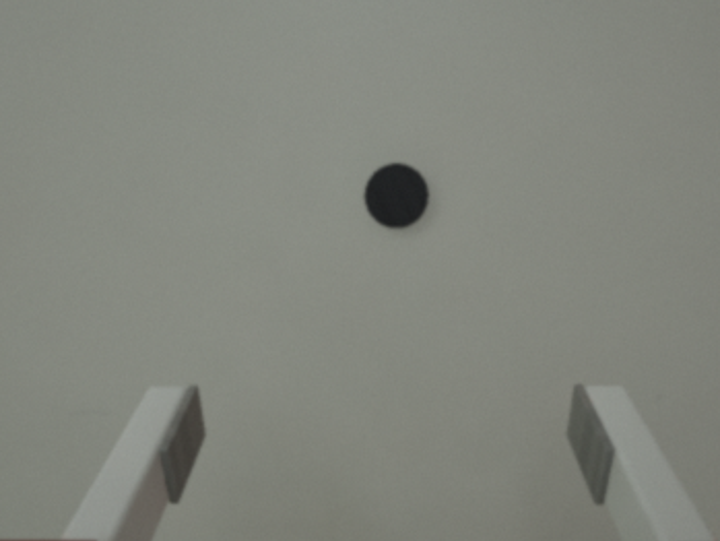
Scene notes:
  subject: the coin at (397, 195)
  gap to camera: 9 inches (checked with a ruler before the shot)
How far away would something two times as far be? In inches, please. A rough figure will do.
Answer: 18 inches.
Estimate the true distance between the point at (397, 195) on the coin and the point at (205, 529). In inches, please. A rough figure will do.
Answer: ~6 inches.
